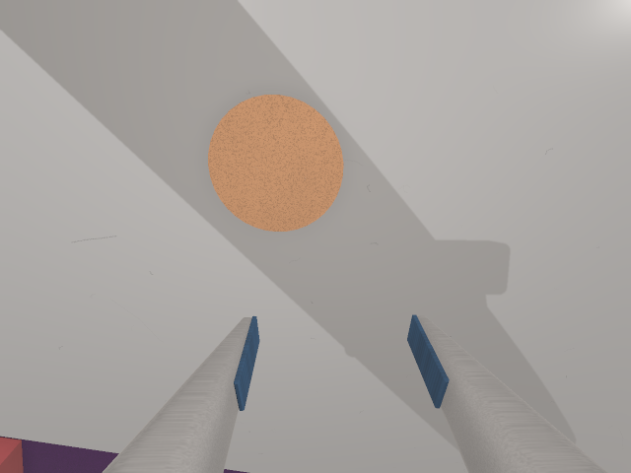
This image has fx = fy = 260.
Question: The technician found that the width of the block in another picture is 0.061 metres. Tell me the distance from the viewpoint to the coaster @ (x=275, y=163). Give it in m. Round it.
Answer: 0.19

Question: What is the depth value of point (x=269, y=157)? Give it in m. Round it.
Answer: 0.19

